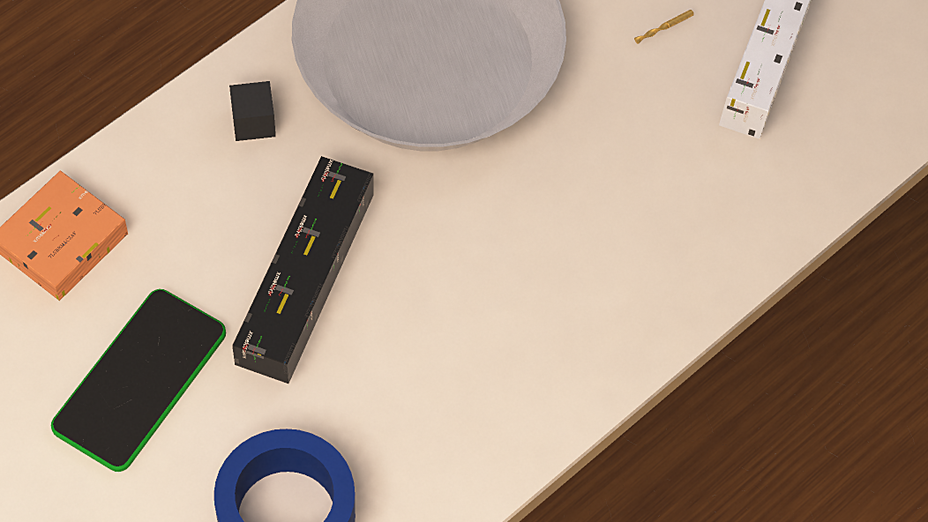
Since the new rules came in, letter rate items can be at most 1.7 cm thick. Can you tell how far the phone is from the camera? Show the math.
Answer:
Actual size ≈ 15.3 cm
Endpoints: (83, 452), (193, 306)
Apparent size = sqrt((193 - 83)^2 + (452 - 306)^2) = 183 px
Focal length ≈ 1980 px
Depth = focal length * actual size / apparent size = 1980 * 15.3 / 183 = 165.5 cm
